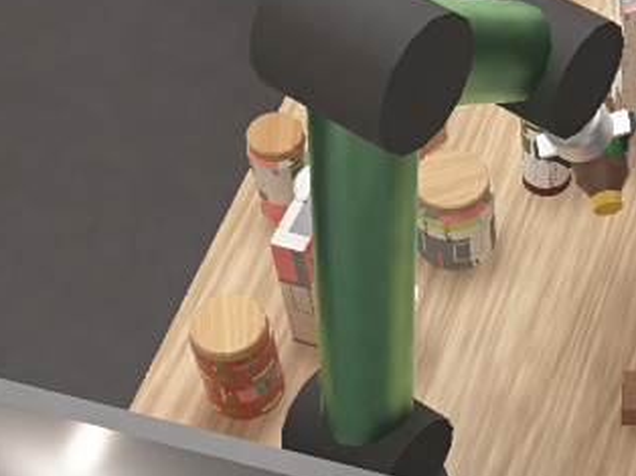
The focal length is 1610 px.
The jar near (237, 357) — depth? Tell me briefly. The depth at the jar near (237, 357) is 159 cm.
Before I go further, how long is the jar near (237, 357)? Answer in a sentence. The longest visible dimension of the jar near (237, 357) is 13 cm.
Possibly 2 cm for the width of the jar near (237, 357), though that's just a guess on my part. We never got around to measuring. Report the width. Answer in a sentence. The physical width of the jar near (237, 357) comes out to 8 cm.
